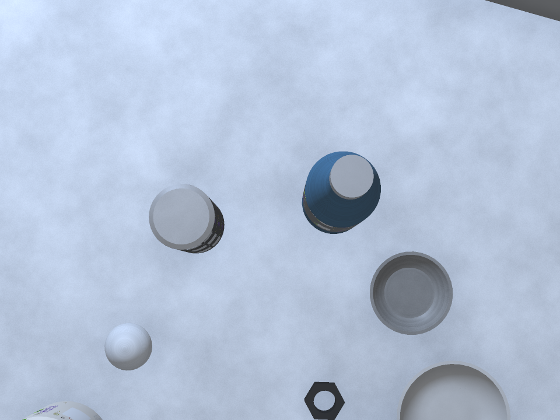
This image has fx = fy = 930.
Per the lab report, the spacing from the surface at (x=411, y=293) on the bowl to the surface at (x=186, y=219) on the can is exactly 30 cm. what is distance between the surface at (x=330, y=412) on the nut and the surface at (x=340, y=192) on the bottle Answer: 34.5 cm
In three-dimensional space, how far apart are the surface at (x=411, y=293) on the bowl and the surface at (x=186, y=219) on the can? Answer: 30 cm
